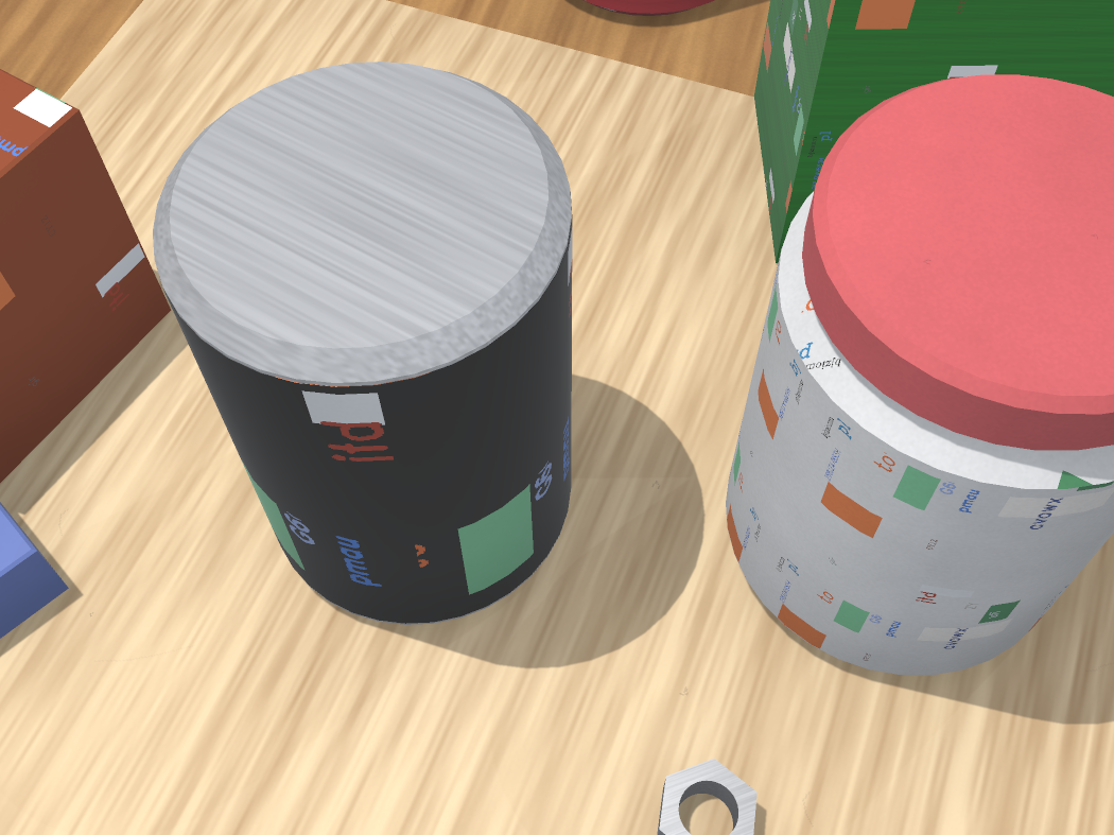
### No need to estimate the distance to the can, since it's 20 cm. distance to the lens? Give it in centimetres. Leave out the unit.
20

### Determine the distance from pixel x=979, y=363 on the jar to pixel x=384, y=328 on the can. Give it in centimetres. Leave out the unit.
9.4

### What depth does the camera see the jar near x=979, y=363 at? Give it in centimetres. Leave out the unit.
19

